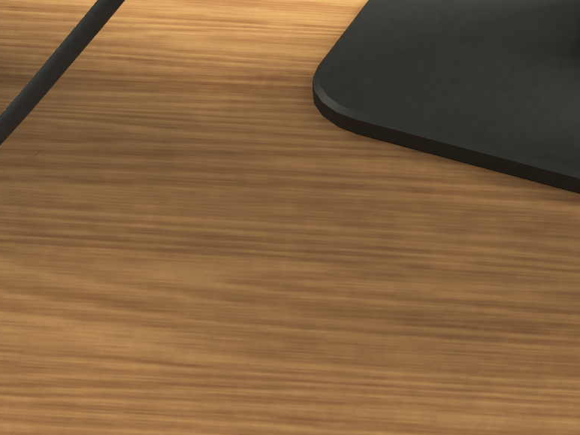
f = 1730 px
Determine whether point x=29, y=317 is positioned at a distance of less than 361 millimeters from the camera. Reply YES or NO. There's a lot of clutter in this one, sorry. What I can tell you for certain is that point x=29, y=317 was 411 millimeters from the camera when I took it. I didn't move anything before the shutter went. NO
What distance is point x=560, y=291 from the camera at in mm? 418 millimeters
